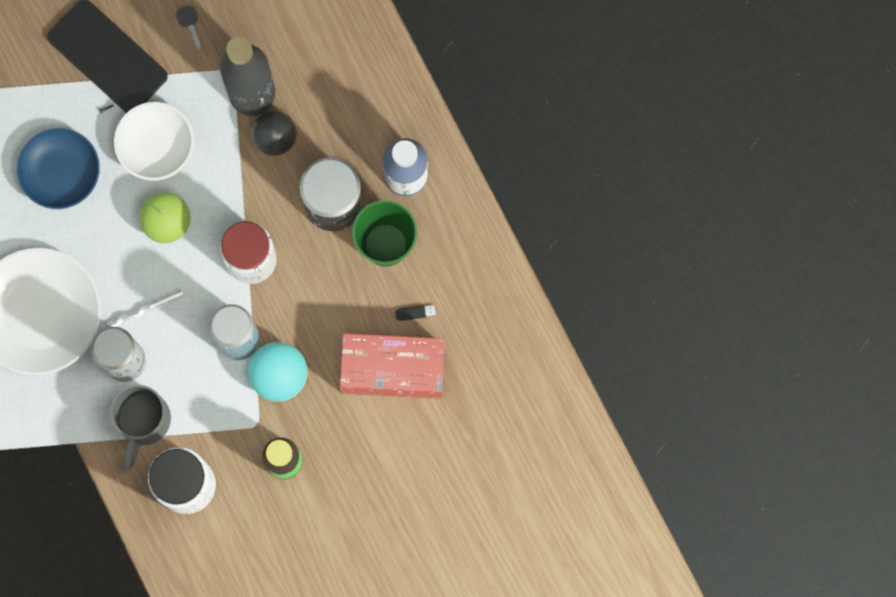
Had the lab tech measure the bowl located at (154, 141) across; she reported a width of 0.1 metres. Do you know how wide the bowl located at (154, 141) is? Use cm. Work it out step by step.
Actual span = 10.0 cm (from the question)
No estimate is needed, so the answer is 10.0 cm.
